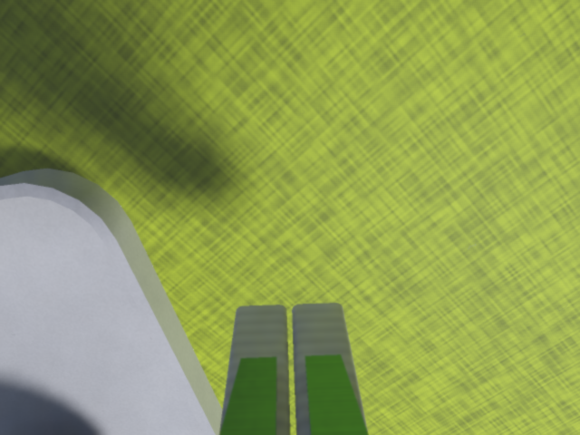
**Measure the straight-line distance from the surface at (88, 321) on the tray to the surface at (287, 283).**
Close to 6.3 cm.

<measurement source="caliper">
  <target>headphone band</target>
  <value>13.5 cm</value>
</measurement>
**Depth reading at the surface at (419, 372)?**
It's roughly 14.9 cm from the lens.

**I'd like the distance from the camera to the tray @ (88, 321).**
13.8 cm from the camera.

